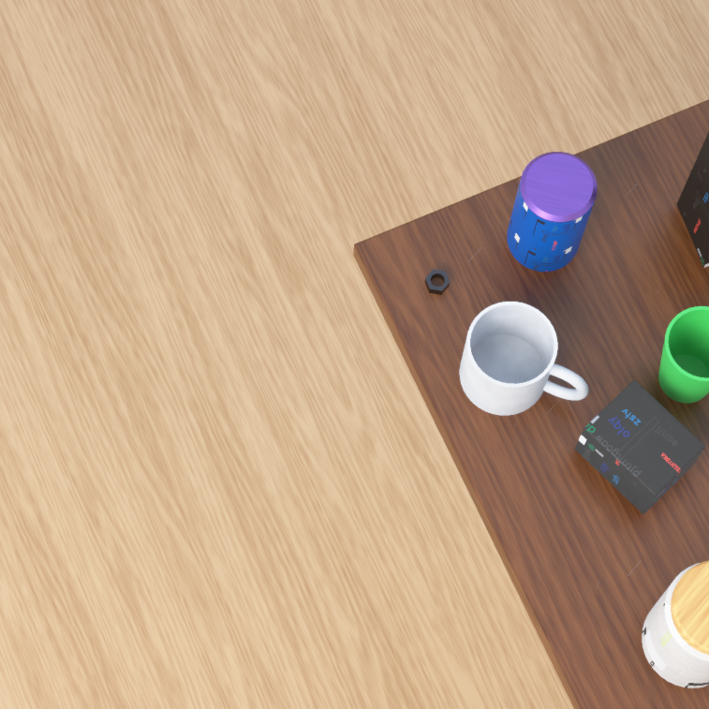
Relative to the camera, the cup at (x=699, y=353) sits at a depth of 1.8 meters.
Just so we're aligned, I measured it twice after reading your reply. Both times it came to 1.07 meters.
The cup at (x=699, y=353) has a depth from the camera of 1.07 meters.
